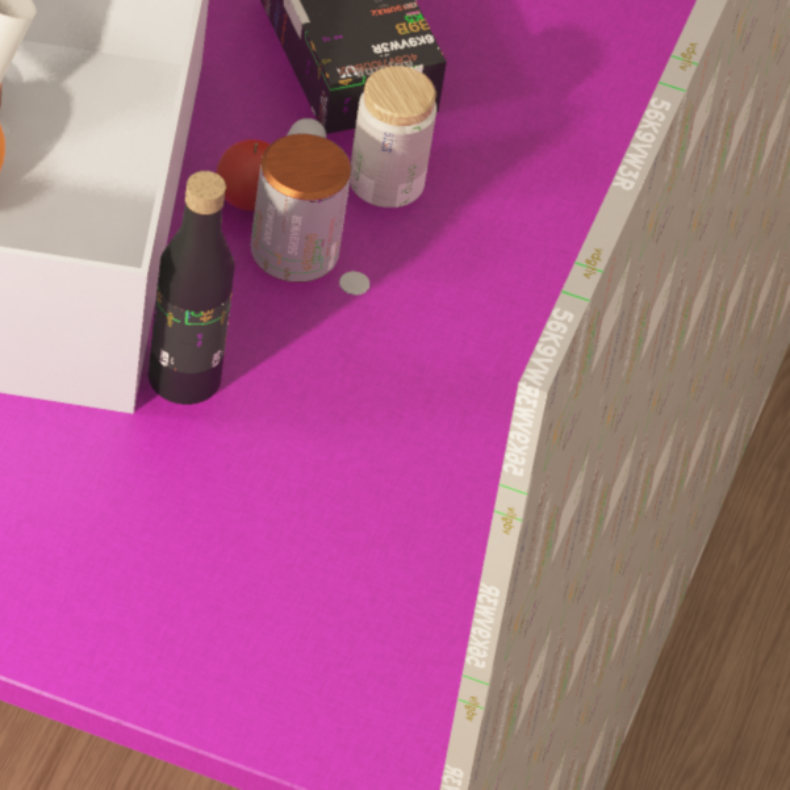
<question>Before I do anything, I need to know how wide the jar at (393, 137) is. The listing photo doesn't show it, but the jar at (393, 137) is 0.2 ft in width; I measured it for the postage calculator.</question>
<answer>0.2 ft</answer>
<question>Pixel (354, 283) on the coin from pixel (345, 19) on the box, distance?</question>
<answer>about 0.8 ft</answer>
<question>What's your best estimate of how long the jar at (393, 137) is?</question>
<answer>about 0.4 ft</answer>
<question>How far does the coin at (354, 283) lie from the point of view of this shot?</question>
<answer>about 12.7 ft</answer>
